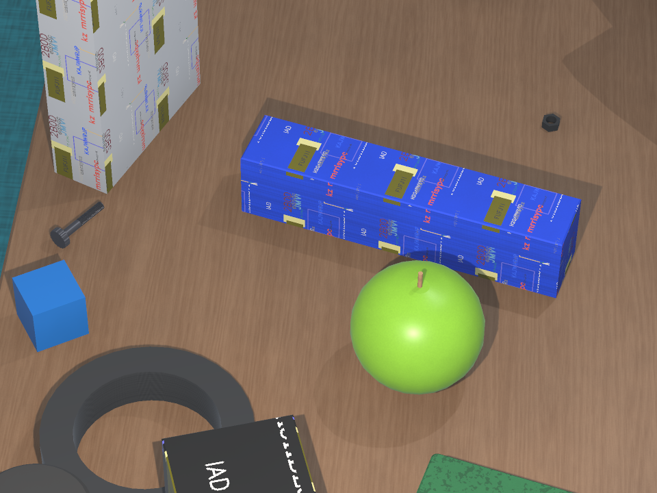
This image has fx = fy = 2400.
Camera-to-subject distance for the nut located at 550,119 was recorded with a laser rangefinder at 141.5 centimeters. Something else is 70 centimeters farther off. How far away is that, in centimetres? It works out to 211.5 centimeters.
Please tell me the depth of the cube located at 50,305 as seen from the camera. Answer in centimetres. 127.8 centimeters.
